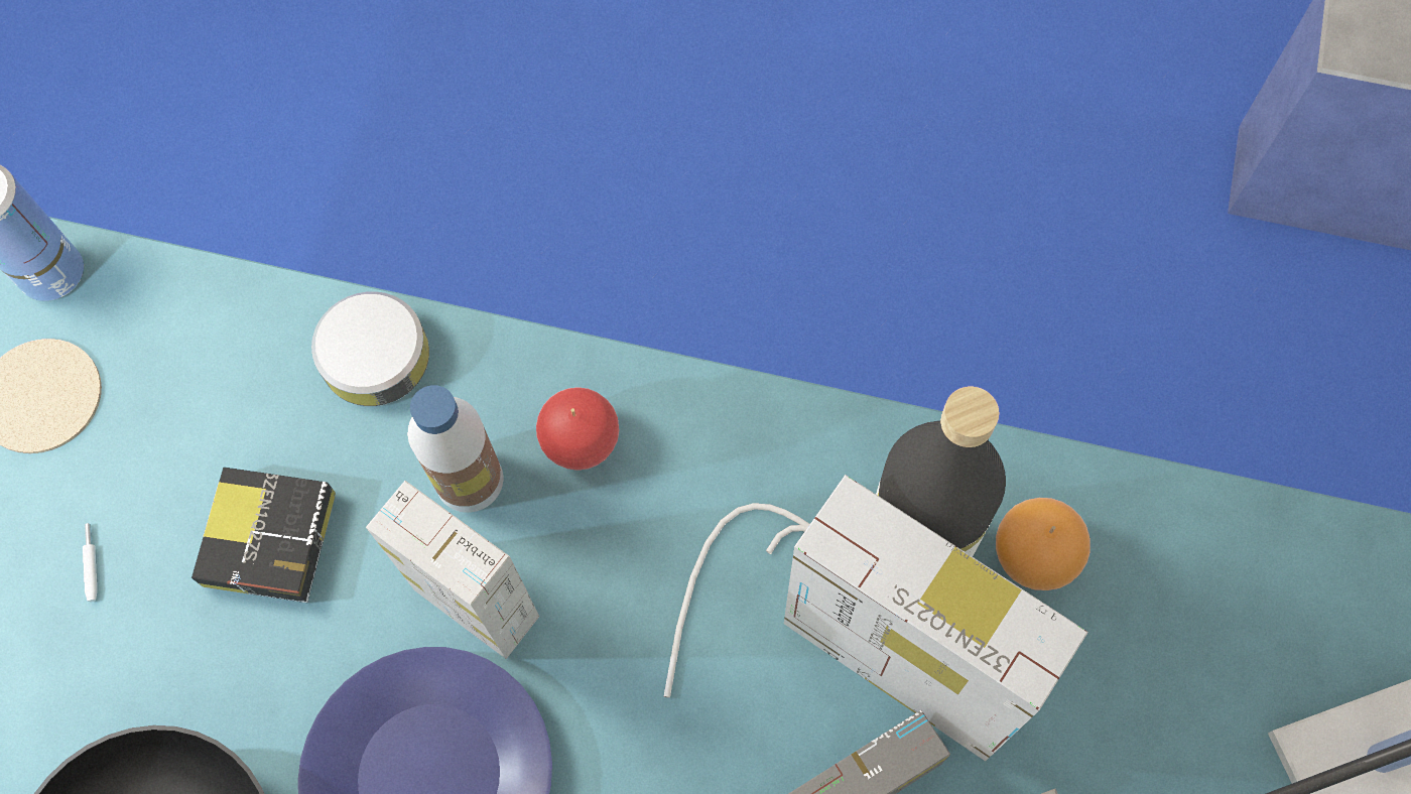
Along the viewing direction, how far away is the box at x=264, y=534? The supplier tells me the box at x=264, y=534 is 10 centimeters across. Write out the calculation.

True span = 10.0 cm (given)
Edges: (208, 520), (320, 548)
Span in pixels = √((320 - 208)² + (548 - 520)²) = 115 px
Focal length ≈ 1530 px
Depth = focal length · true span / span in pixels = 1530 · 10.0 / 115 = 133.0 cm
